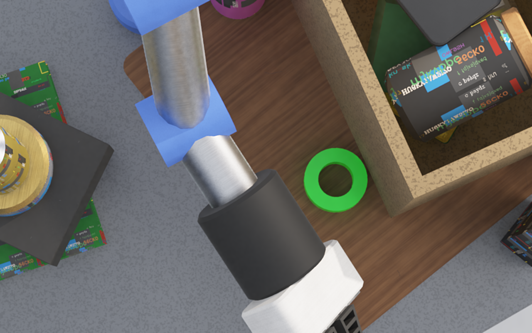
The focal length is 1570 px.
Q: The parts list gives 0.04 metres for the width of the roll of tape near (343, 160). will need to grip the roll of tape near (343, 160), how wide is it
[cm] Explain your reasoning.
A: Physical size = 4.0 cm (given)
There's nothing to calculate: the width is 4.0 cm.
